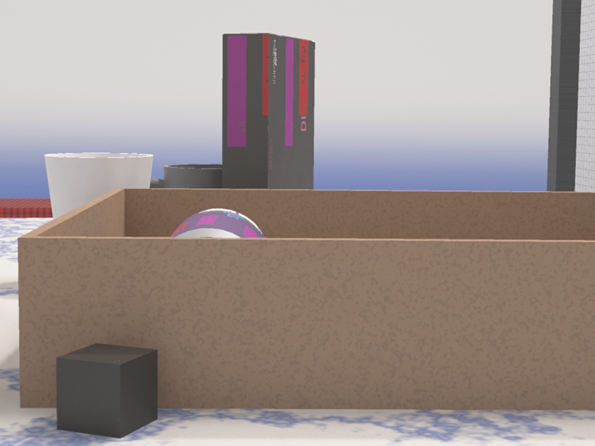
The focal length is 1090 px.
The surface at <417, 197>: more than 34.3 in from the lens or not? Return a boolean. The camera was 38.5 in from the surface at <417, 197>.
True
